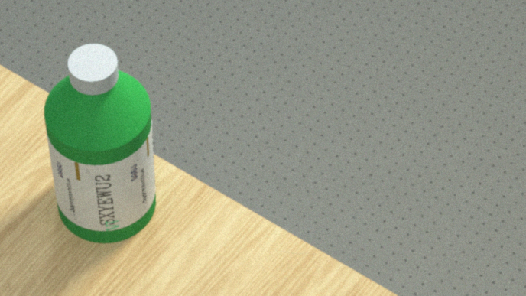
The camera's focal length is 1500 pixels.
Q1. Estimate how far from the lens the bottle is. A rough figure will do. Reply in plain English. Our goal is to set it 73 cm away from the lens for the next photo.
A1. Roughly 92 cm from the viewpoint.

